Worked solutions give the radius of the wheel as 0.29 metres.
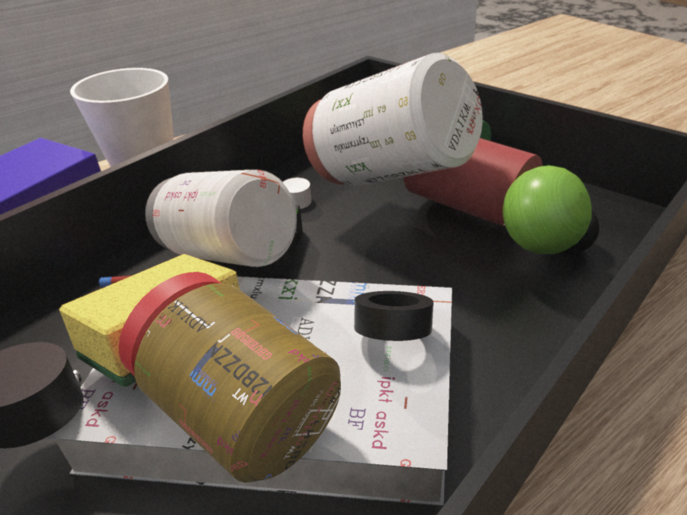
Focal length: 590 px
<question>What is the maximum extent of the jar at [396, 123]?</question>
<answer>approximately 0.151 metres</answer>
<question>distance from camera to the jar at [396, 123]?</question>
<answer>approximately 0.428 metres</answer>
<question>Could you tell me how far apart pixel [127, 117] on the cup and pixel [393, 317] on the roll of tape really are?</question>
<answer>approximately 0.383 metres</answer>
